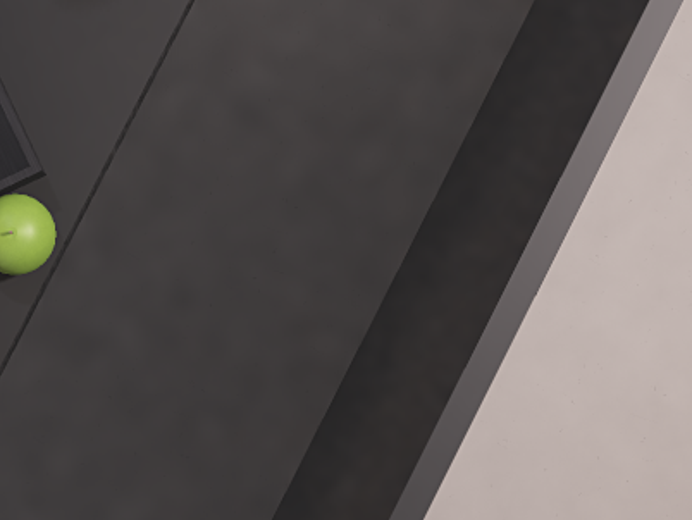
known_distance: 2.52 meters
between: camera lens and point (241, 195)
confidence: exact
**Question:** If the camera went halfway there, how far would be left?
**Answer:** 1.26 meters.

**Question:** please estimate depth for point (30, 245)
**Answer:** ~1.8 meters.

